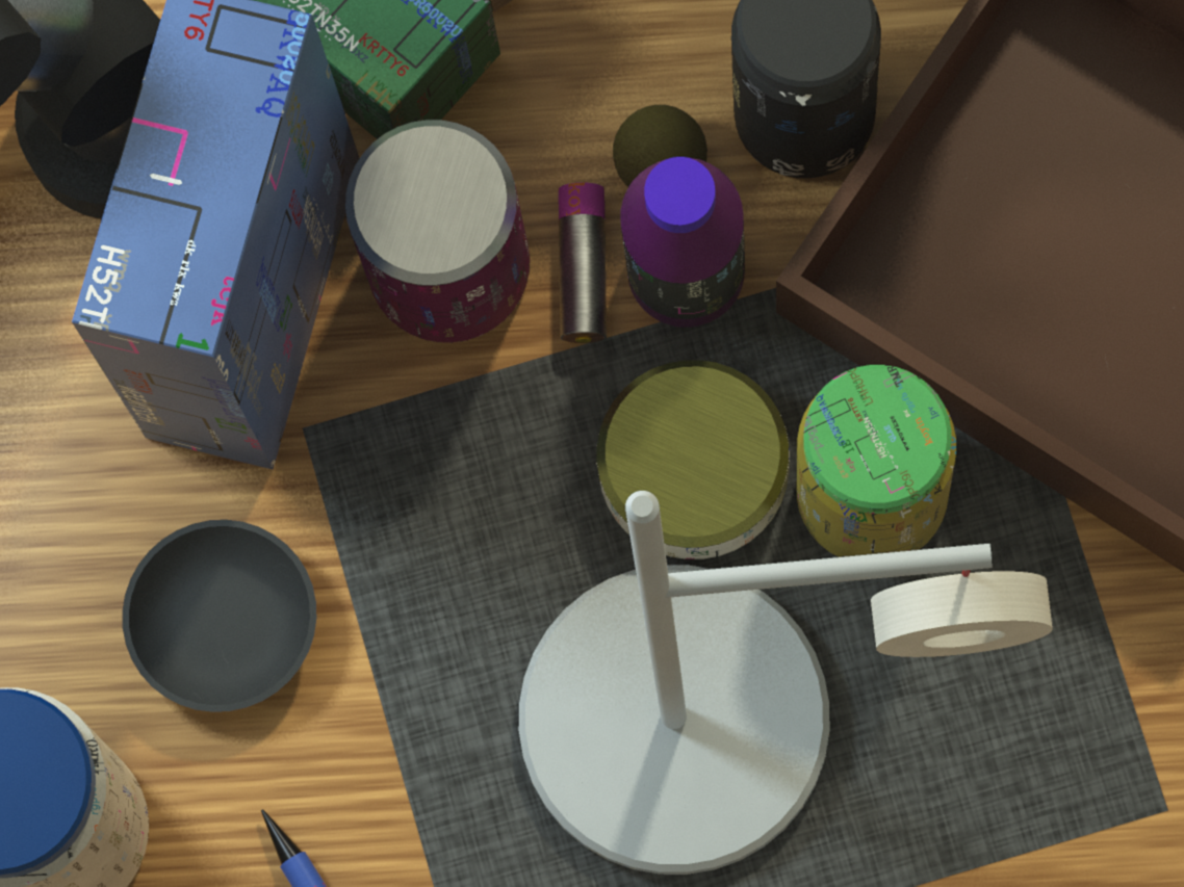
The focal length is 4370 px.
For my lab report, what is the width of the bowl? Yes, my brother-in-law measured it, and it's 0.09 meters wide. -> 0.09 meters.
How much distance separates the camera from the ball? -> About 2.04 meters.
